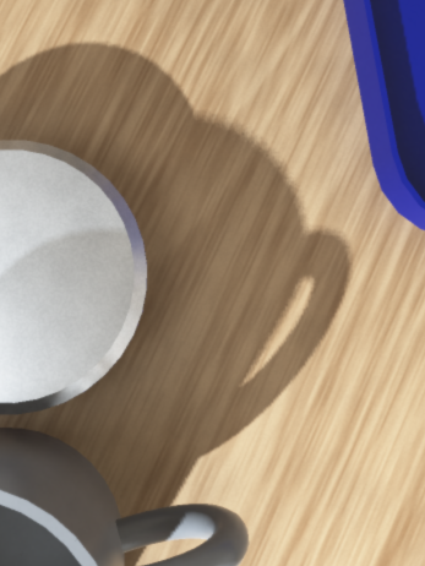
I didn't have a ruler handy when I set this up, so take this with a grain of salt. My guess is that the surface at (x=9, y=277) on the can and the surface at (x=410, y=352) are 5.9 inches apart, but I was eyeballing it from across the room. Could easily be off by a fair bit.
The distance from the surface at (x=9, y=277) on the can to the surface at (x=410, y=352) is 5.6 inches.
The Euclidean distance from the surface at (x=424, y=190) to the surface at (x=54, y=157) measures 5.2 inches.
